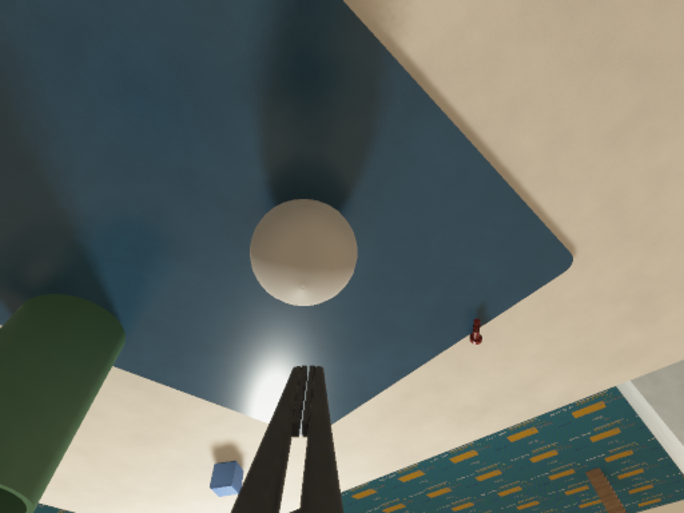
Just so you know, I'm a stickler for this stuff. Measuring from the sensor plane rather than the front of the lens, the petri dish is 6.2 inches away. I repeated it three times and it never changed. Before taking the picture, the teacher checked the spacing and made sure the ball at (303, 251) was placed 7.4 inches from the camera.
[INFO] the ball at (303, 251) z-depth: 7.4 inches
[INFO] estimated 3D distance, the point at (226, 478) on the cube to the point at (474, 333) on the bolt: 13.6 inches
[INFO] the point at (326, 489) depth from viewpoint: 3.4 inches
